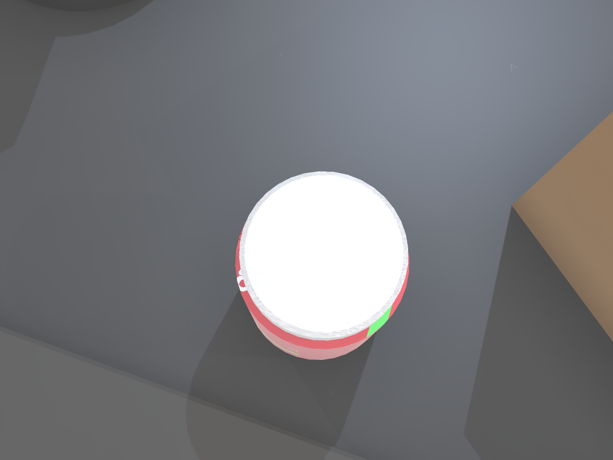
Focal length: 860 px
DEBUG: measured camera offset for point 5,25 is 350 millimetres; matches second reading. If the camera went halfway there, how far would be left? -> 175 millimetres.
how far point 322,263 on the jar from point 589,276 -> Roughly 116 millimetres.
